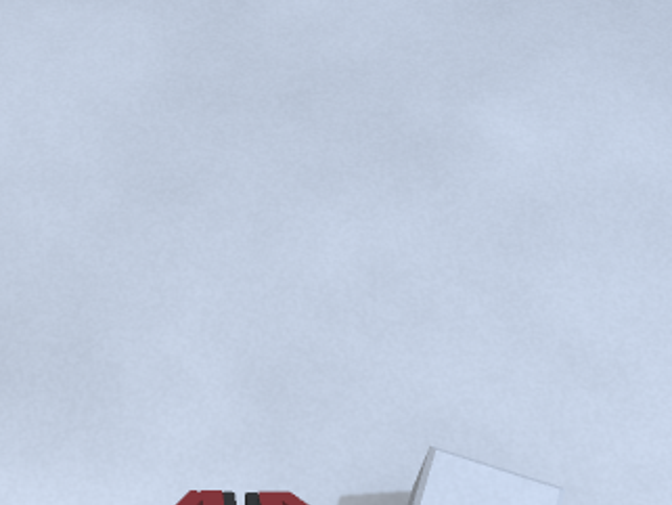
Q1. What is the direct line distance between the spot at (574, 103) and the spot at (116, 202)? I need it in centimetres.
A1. 8 centimeters.

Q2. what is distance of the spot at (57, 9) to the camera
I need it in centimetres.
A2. 23.6 centimeters.

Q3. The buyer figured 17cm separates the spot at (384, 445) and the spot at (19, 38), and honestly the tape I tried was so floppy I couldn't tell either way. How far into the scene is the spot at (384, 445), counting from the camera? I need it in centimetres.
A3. 19.5 centimeters.

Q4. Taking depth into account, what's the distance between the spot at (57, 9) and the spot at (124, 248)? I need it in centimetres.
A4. 5.3 centimeters.

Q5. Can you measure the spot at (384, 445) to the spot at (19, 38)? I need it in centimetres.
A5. 9.8 centimeters.

